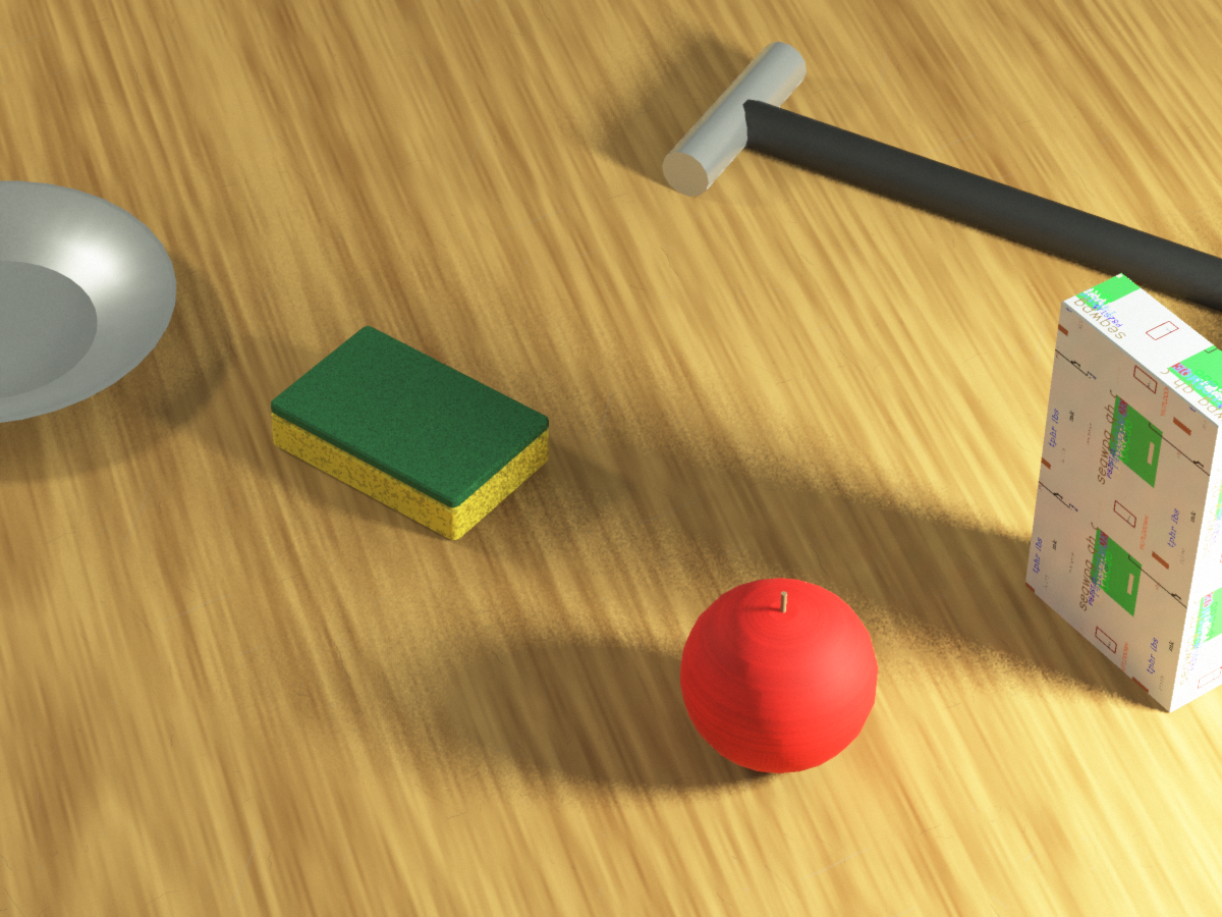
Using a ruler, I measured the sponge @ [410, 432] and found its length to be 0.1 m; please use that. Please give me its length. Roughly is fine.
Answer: No need to estimate: it's 0.1 m.
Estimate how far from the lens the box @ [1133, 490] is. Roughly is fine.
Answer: That's 1.3 m.
